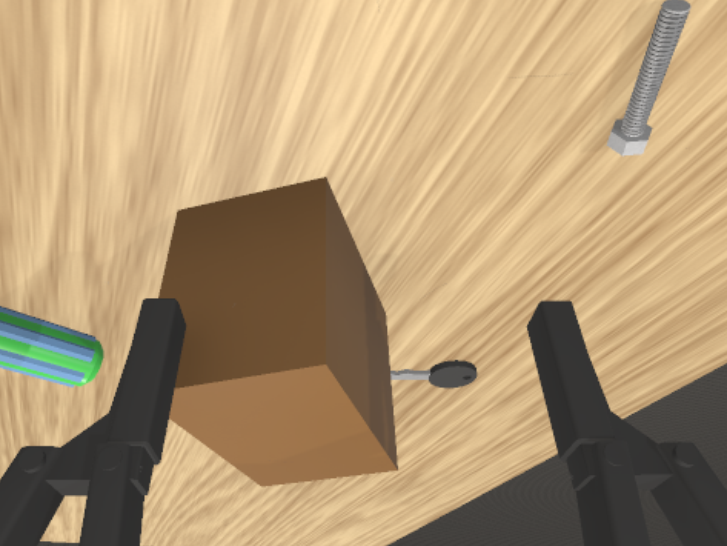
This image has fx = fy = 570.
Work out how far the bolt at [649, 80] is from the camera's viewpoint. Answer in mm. I'd estimate 138 mm.
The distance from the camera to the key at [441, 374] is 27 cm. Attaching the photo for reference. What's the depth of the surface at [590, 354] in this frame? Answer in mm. Depth: 267 mm.
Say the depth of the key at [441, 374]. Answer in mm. No need to estimate: it's 270 mm.
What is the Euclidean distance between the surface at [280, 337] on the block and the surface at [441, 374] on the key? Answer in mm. 145 mm
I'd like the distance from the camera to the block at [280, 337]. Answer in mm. That's 141 mm.
